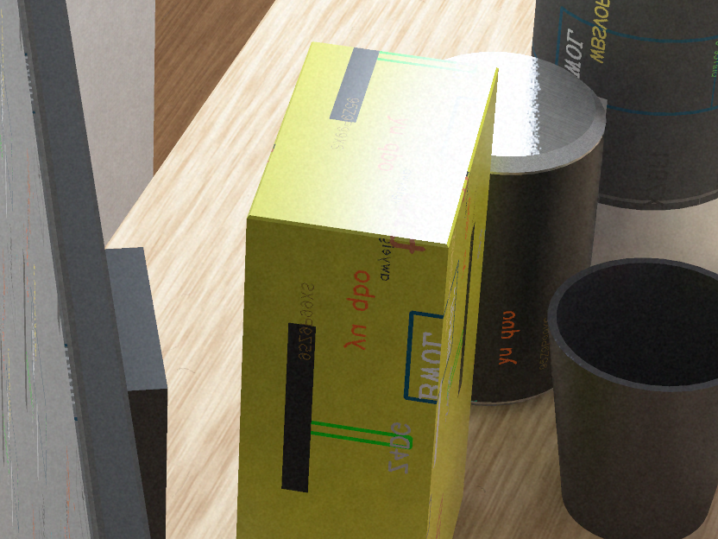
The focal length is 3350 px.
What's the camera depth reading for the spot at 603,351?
117.2 cm.
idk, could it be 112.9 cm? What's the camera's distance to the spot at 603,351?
117.2 cm.
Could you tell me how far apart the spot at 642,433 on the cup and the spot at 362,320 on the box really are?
14.8 cm.
